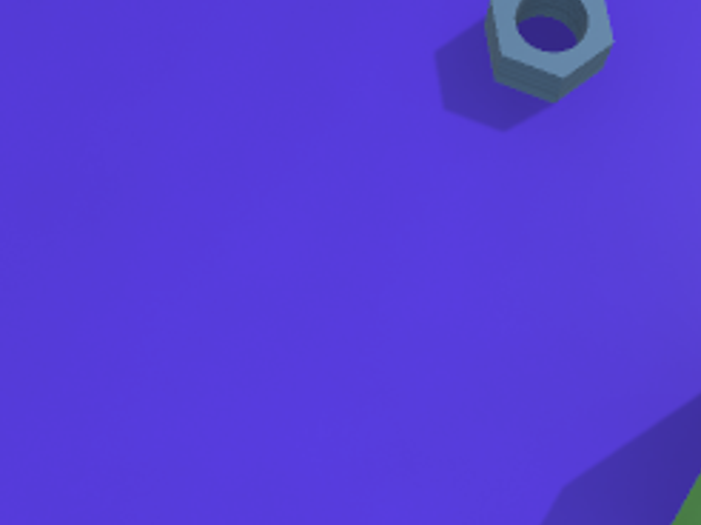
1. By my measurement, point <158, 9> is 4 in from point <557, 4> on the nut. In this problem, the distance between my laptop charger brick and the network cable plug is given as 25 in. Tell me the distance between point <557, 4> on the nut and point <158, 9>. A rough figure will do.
4 in
